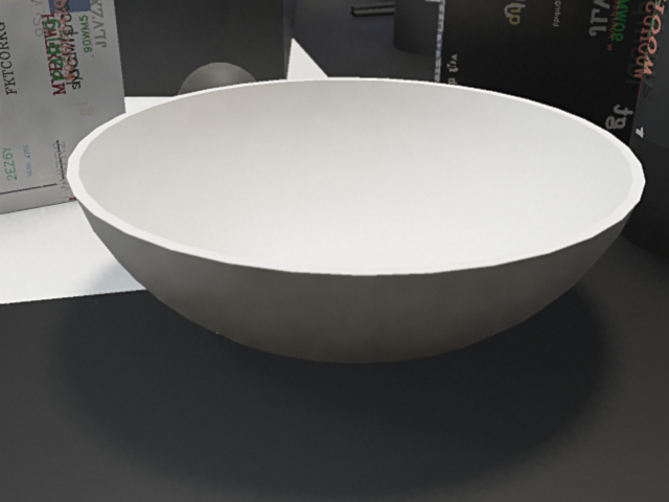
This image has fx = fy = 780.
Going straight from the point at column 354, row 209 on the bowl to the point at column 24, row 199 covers 135 millimeters.
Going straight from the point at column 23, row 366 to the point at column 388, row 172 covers 151 millimeters.
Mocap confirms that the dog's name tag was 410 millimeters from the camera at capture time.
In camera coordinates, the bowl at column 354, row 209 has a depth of 298 millimeters.
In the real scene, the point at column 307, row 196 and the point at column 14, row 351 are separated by 122 millimeters, point to point.
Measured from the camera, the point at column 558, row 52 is 365 millimeters away.
